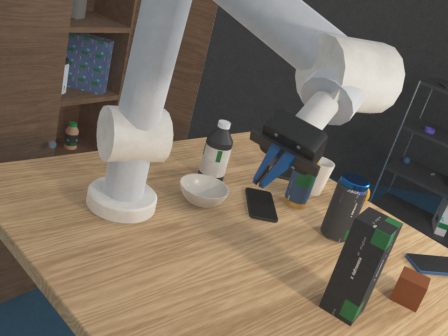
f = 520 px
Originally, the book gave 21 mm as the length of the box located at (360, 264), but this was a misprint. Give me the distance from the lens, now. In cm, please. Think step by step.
Real span: about 20.4 cm
Edges: (335, 316), (382, 213)
Span in the image = sqrt((382 - 335)^2 + (316 - 213)^2) = 113 px
Depth = focal length * real span / span in the image = 520 * 20.4 / 113 = 93.9 cm
